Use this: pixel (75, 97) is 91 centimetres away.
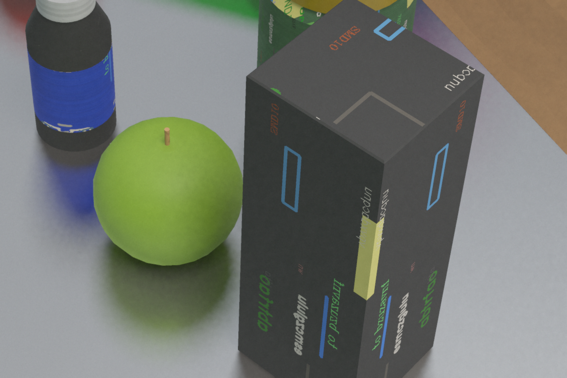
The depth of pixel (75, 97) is 91 centimetres.
